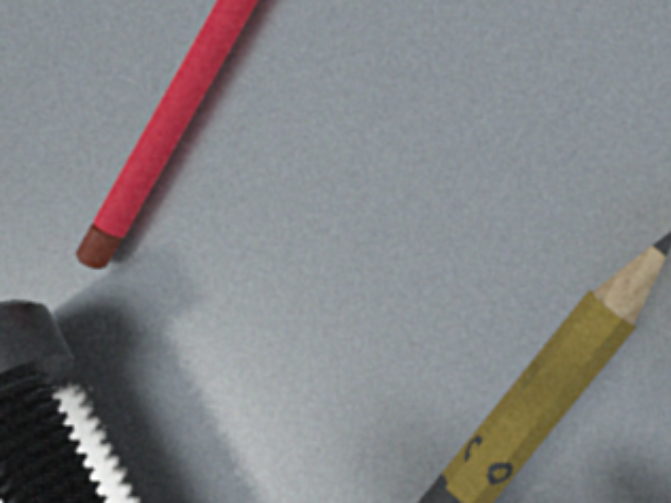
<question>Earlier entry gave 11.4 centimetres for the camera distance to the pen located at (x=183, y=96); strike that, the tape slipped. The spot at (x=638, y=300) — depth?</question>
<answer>Approx. 15.3 centimetres.</answer>
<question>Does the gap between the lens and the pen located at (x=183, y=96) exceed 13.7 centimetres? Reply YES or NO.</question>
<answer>YES.</answer>
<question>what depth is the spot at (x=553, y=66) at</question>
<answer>Approx. 16.7 centimetres.</answer>
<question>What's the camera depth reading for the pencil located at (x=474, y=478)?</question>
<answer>Approx. 16.2 centimetres.</answer>
